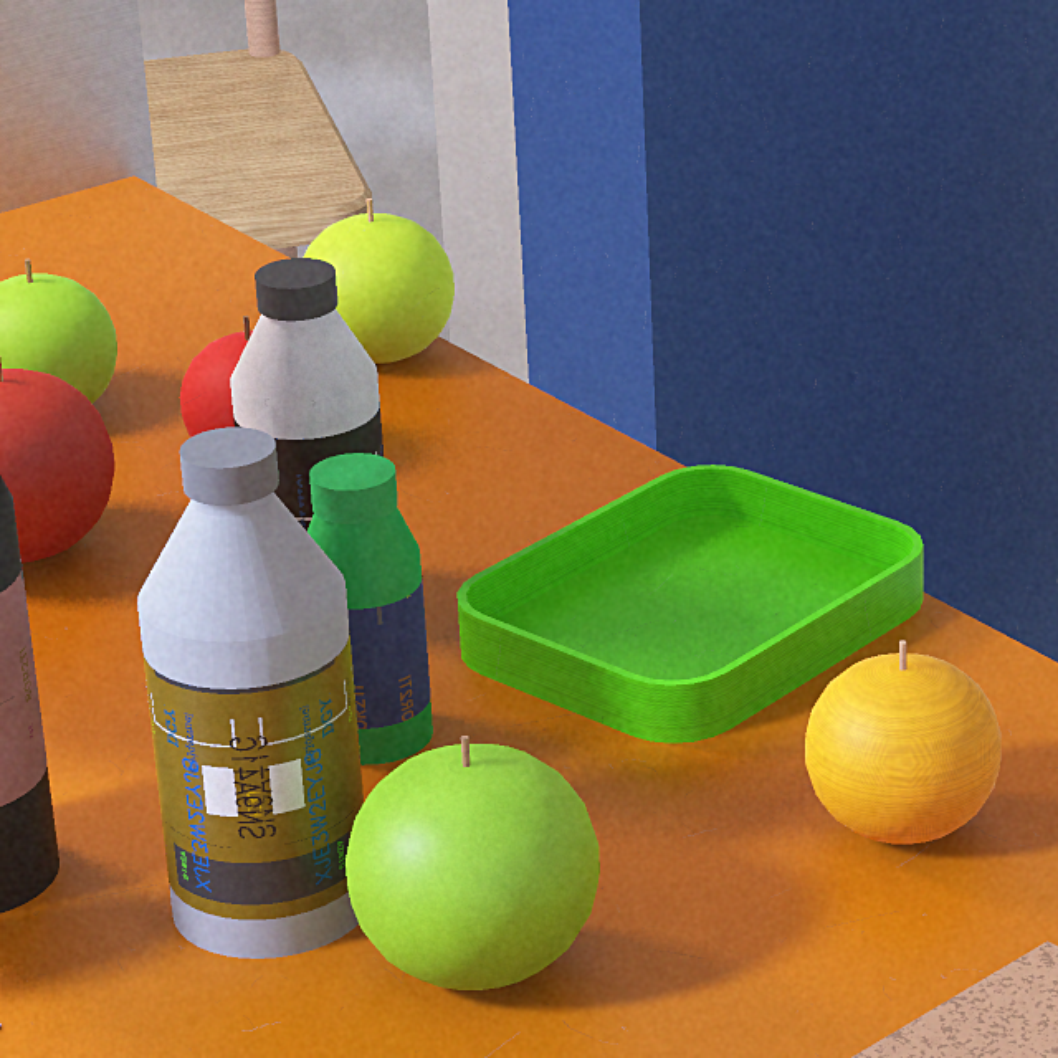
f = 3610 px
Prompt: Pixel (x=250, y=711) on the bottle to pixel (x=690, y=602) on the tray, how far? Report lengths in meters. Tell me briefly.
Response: Somewhere around 0.286 m.

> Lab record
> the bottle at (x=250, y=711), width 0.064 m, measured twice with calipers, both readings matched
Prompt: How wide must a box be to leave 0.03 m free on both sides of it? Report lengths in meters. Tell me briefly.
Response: It works out to 0.124 m.

